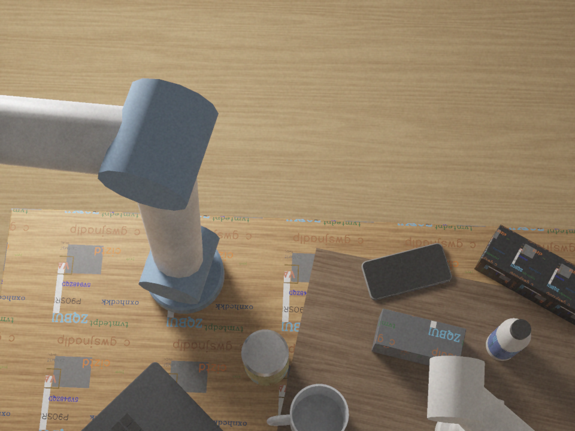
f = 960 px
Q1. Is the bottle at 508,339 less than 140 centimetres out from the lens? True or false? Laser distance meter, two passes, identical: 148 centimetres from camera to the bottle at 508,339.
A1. false

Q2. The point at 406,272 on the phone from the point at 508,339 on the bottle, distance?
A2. 22.4 centimetres

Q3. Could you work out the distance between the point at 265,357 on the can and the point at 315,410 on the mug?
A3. 14.9 centimetres

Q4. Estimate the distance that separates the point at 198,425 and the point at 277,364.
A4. 18.2 centimetres

